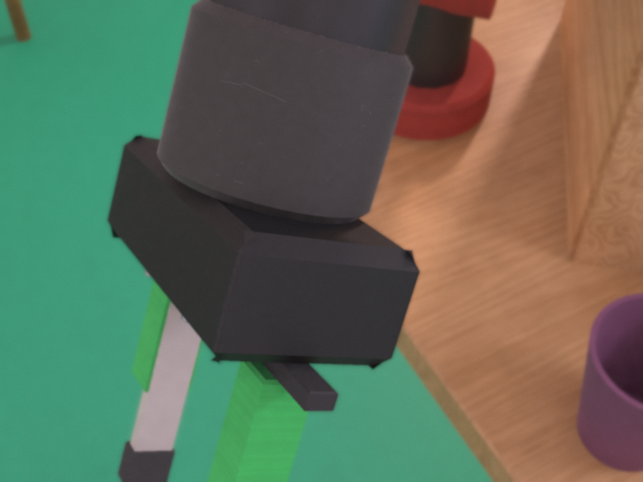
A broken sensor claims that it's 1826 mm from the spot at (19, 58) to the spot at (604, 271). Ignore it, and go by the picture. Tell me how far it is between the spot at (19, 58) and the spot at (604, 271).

approx. 1358 mm

